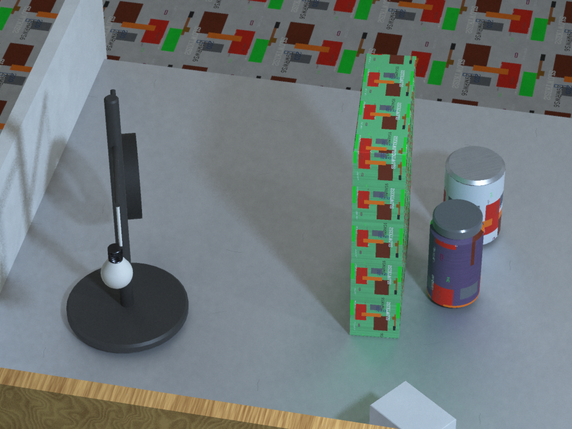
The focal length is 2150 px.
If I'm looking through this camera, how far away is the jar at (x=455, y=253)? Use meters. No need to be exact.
2.6
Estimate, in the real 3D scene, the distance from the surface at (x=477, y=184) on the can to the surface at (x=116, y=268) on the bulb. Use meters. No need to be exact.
0.5
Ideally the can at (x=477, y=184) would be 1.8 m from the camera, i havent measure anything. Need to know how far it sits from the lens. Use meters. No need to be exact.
2.6
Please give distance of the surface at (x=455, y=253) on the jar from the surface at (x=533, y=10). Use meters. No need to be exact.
2.1
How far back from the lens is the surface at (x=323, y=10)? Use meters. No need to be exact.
4.6
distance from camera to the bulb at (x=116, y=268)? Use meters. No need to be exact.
2.4
